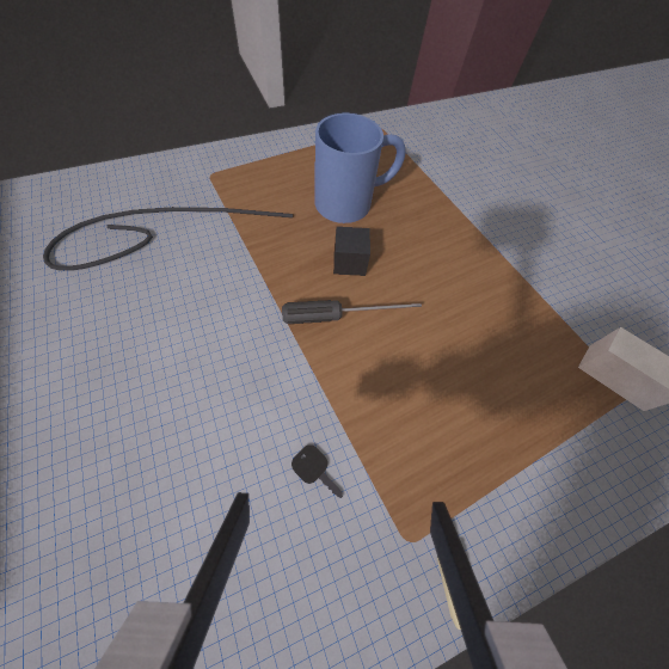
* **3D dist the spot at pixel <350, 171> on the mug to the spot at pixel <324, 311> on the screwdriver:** 14 centimetres
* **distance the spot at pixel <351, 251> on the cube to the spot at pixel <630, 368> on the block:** 26 centimetres
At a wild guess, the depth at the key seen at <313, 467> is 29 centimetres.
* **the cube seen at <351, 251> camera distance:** 33 centimetres
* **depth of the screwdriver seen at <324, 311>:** 32 centimetres
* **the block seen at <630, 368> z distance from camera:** 29 centimetres
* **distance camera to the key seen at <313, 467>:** 27 centimetres
